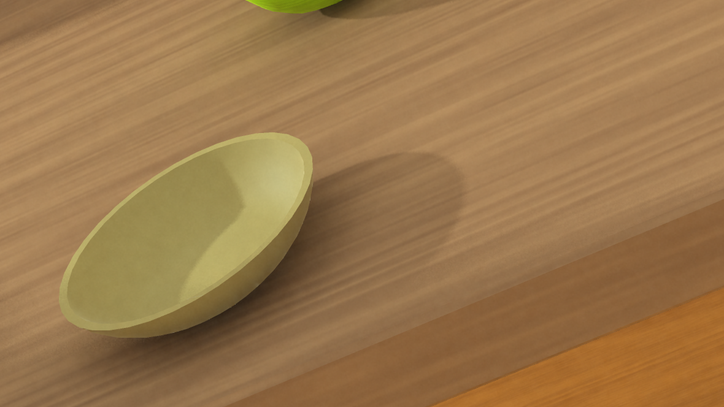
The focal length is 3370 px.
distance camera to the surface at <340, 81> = 43.6 in
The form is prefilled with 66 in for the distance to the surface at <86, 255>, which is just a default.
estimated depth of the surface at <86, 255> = 41.7 in
